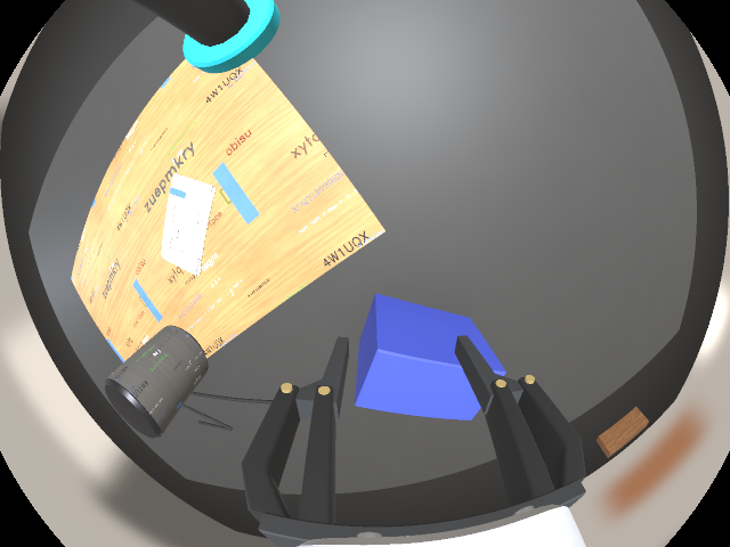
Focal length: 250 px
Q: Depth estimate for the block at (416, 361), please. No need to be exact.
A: ~13 cm
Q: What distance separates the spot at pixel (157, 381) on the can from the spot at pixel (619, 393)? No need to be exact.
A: ~264 cm
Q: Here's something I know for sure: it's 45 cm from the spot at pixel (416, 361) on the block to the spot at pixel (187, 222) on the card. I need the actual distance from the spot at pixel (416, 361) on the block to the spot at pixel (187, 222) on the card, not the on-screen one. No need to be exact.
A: 45 cm
